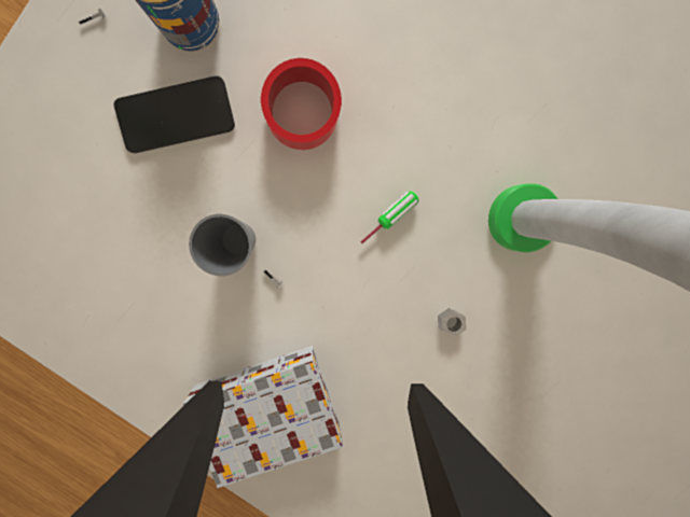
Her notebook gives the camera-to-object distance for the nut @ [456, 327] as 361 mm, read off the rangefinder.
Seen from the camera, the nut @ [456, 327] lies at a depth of 361 mm.
